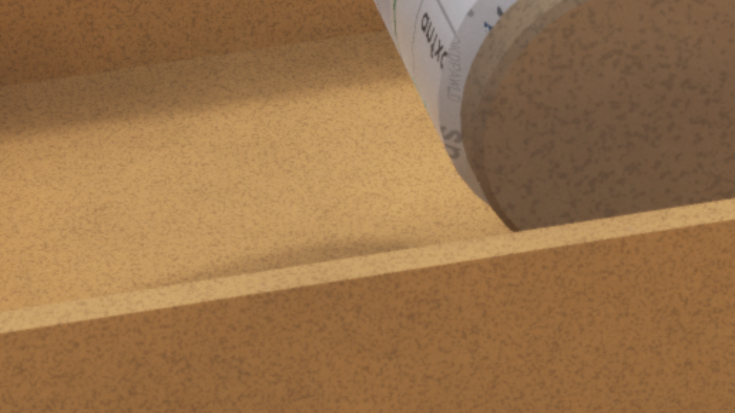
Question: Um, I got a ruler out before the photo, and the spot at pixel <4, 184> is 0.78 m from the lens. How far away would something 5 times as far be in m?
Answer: 3.9 m.

